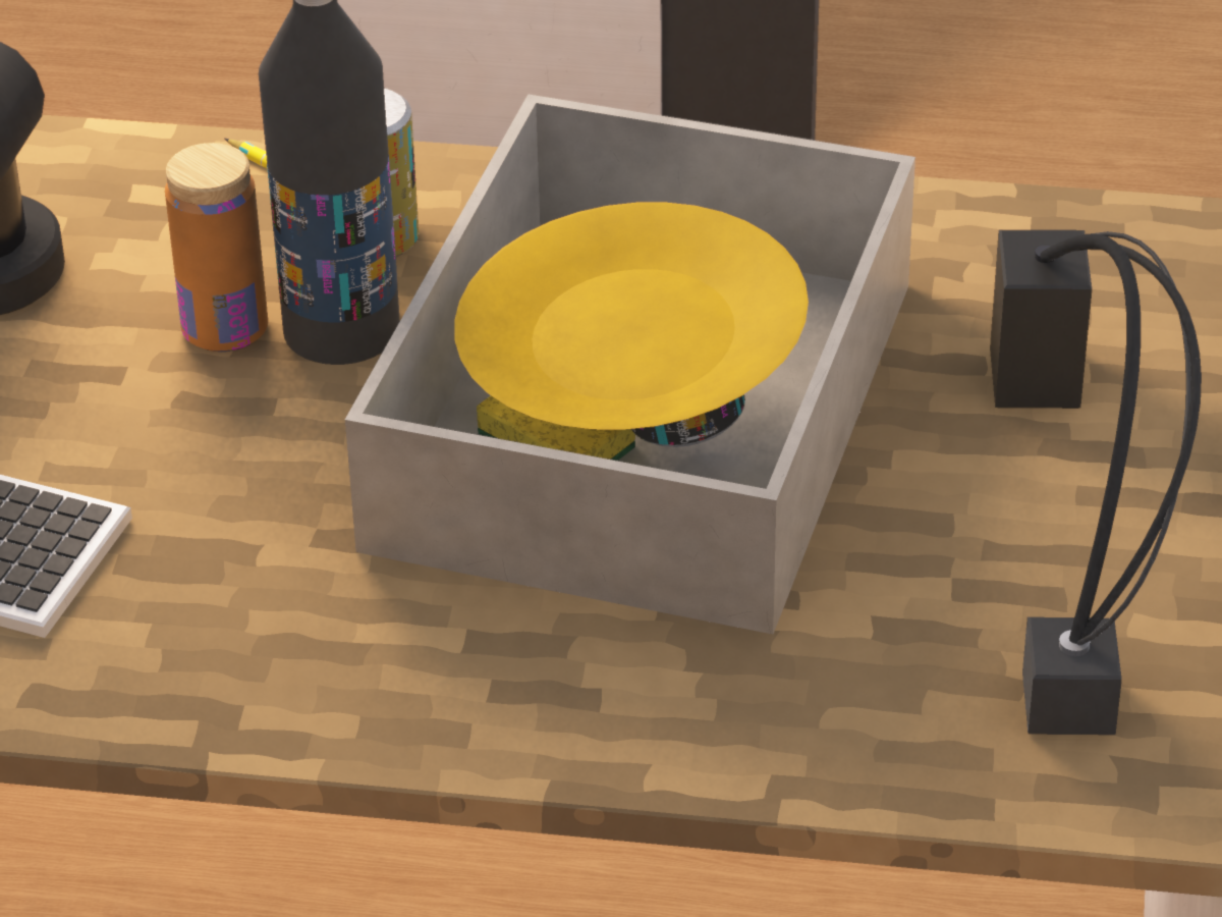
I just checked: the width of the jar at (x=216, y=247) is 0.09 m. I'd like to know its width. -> 0.09 m
